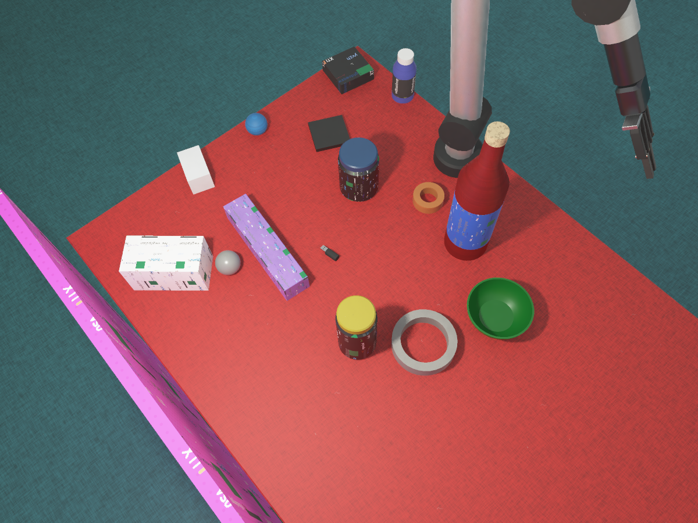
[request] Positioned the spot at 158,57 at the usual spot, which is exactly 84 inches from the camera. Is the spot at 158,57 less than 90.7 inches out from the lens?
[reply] yes
